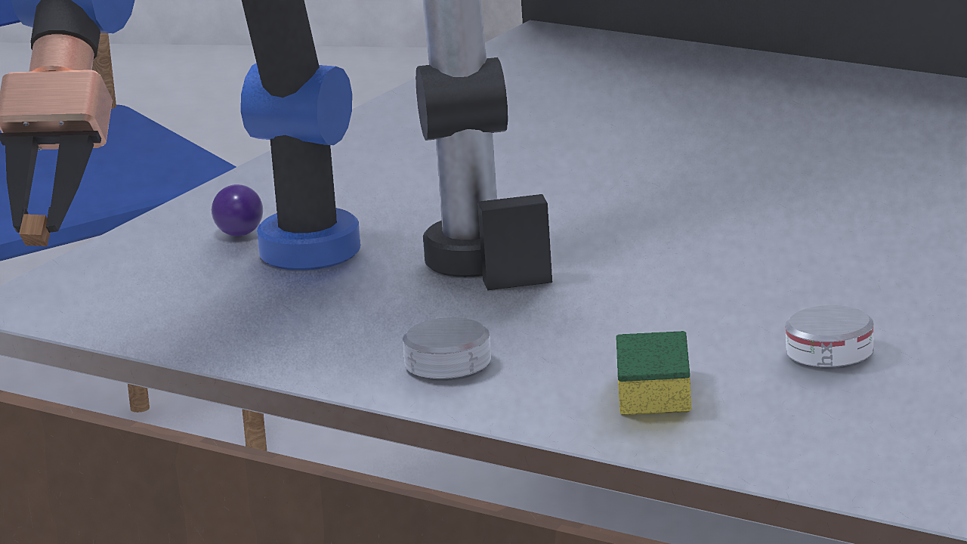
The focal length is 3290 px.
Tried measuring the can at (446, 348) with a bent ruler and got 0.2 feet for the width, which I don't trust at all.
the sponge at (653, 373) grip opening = 0.2 feet.
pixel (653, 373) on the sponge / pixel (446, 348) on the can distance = 0.7 feet.
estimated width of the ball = 0.2 feet.
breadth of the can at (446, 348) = 0.3 feet.
